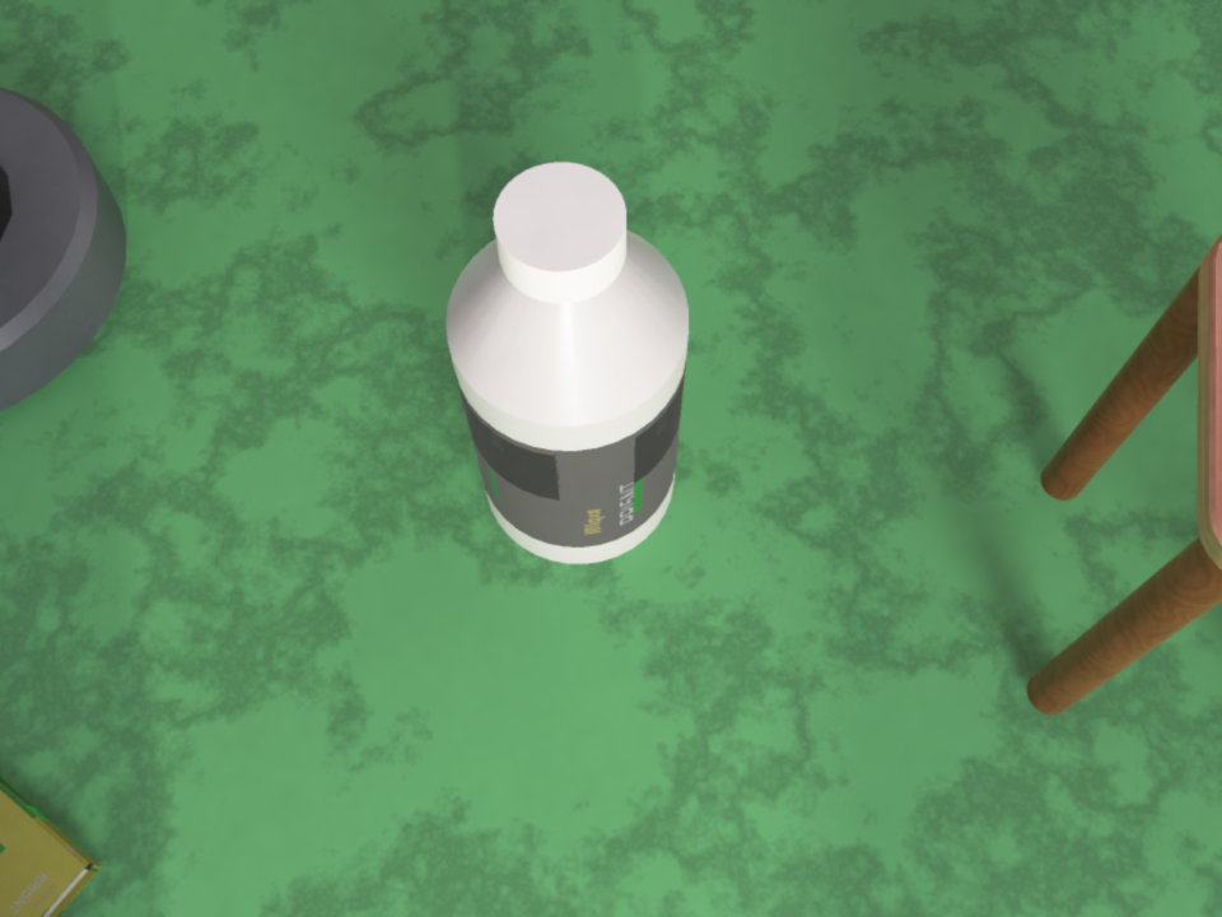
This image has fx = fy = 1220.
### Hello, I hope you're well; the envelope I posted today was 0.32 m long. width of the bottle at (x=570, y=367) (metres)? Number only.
0.06

